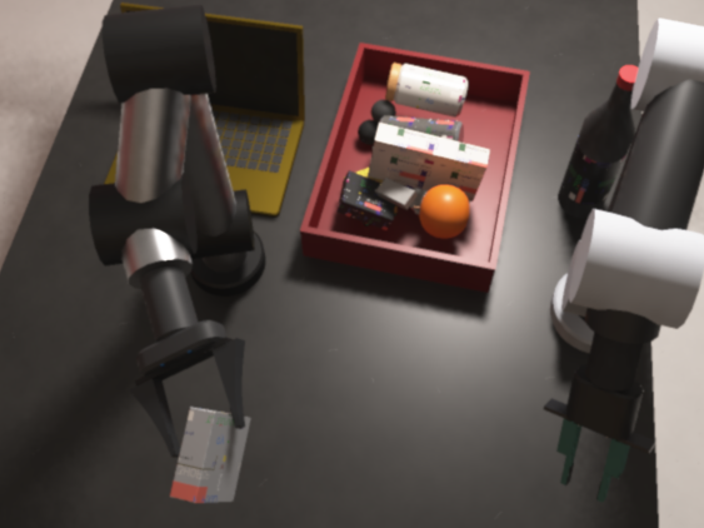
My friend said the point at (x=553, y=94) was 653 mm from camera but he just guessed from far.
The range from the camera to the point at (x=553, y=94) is 1466 mm.
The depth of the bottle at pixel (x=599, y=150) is 1183 mm.
